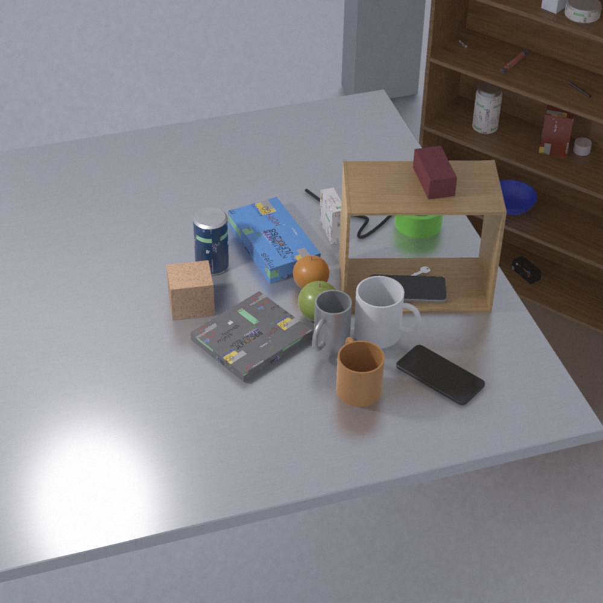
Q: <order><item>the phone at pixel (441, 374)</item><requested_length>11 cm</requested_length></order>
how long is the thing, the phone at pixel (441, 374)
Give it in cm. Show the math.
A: Depth ≈ 235.7 cm
Edge pixels: (405, 354), (475, 394)
Span in pixels = √((475 - 405)² + (394 - 354)²) = 81 px
Focal length ≈ 1320 px
Physical span = depth · span in pixels / focal length = 235.7 · 81 / 1320 = 14.5 cm
